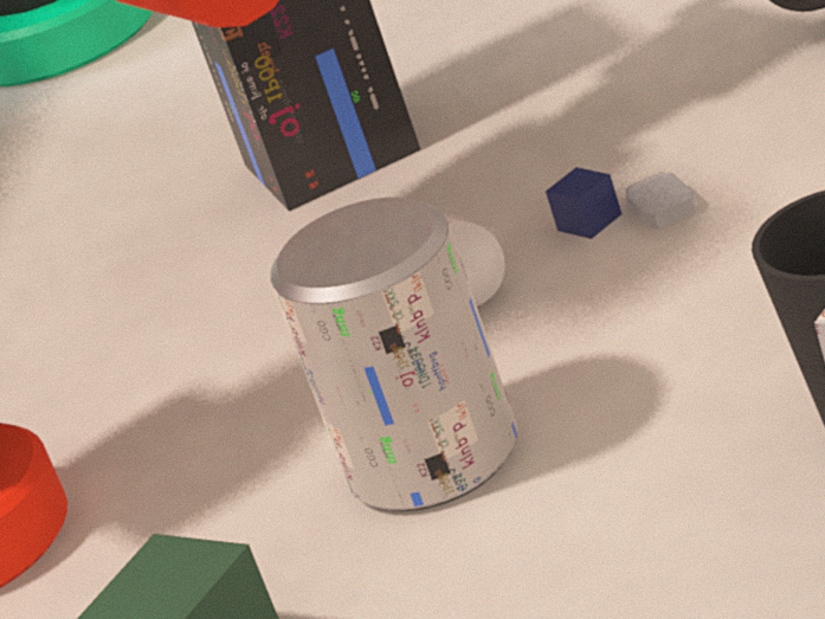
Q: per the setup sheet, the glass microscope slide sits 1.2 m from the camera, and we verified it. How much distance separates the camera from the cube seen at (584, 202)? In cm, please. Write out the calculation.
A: Physical span ≈ 3.1 cm
Edge pixels: (552, 213), (615, 193)
Span in pixels = √((615 − 552)² + (213 − 193)²) = 66 px
Focal length ≈ 2690 px
Distance from the camera = focal length × physical span ÷ span in pixels = 2690 × 3.1 ÷ 66 = 126.3 cm
